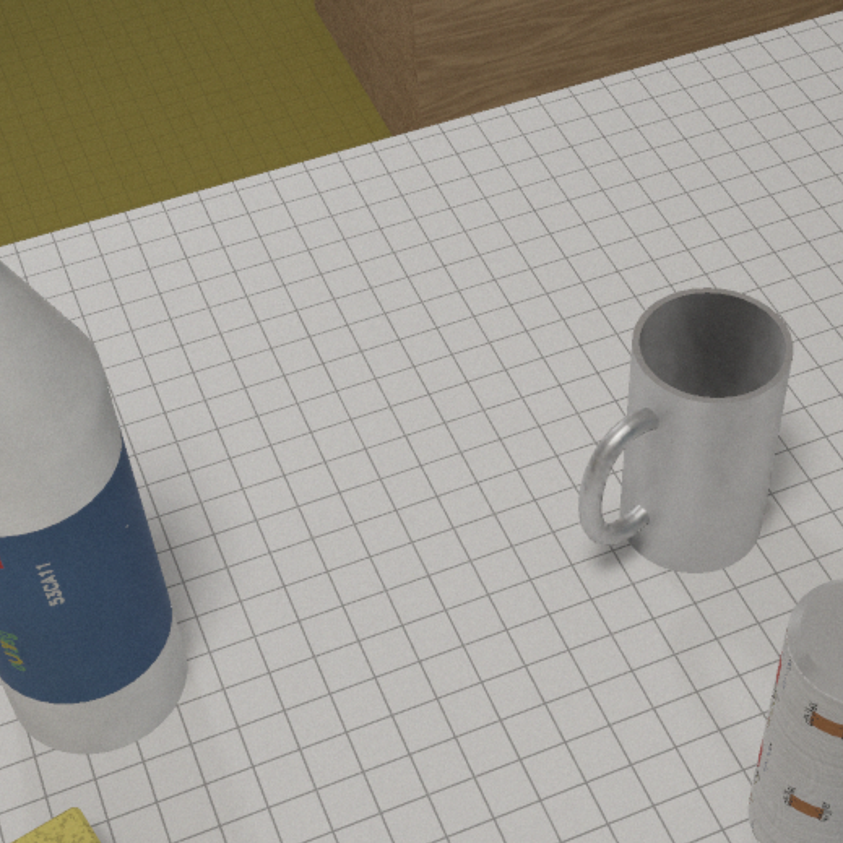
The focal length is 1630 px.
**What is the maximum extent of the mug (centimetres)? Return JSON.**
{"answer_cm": 12.8}

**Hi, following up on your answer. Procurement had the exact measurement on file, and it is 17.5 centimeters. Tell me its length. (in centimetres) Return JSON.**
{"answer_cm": 17.5}

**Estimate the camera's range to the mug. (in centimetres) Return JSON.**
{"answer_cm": 91.4}

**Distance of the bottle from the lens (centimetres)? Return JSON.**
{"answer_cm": 73.8}

